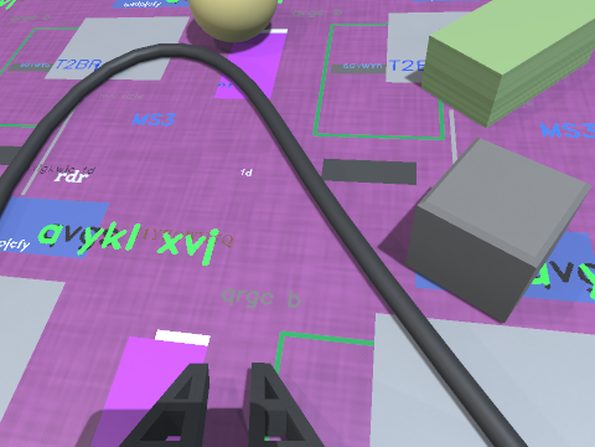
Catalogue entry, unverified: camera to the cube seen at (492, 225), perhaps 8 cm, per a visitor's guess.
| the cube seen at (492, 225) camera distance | 12 cm |
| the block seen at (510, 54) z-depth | 17 cm |
